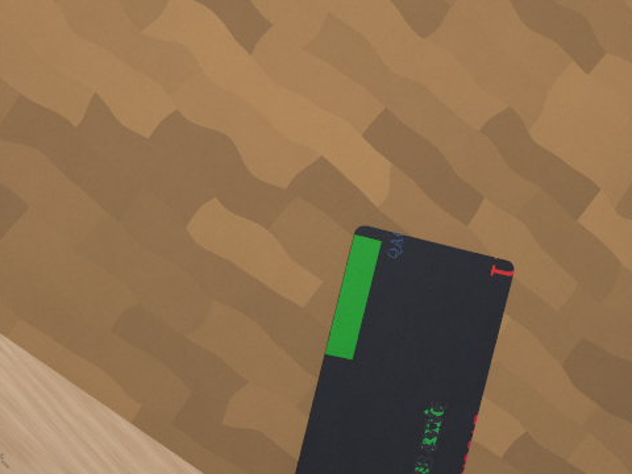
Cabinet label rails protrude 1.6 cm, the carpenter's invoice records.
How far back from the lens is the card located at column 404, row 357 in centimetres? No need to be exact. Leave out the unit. 17
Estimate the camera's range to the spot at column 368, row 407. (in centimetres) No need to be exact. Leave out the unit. 17
